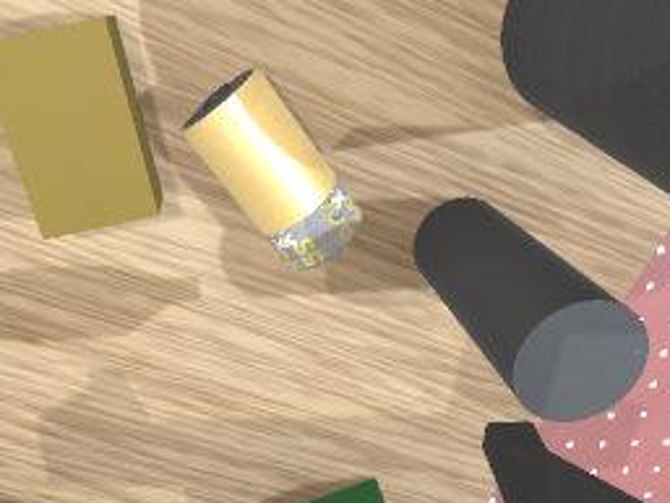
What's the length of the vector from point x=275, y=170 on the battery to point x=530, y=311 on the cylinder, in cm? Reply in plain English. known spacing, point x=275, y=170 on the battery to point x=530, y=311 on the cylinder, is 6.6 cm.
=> I get 6.6 cm.
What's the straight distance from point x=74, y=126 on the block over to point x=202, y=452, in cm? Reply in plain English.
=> Straight line: 11 cm.
